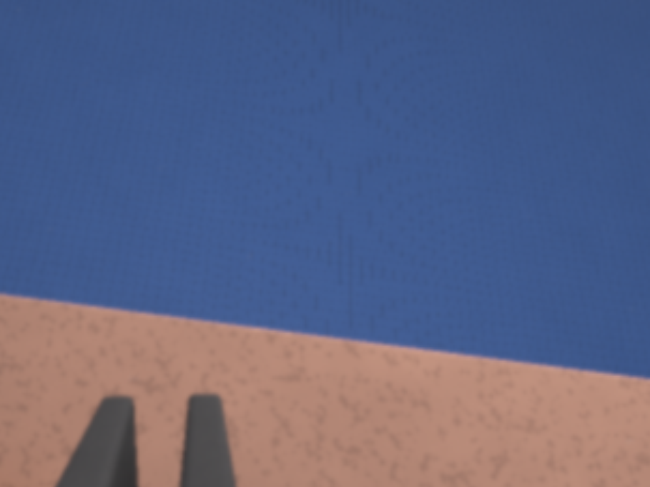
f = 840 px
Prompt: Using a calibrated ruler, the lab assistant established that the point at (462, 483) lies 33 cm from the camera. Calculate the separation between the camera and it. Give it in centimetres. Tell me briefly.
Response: 33 centimetres from the camera.

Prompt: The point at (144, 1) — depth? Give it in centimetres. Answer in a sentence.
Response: The depth is 157.2 centimetres.

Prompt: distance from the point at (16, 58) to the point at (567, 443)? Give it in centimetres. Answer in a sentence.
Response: I get 131.6 centimetres.

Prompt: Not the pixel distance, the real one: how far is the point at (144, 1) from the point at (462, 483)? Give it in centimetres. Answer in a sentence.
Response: It comes to 141.7 centimetres.

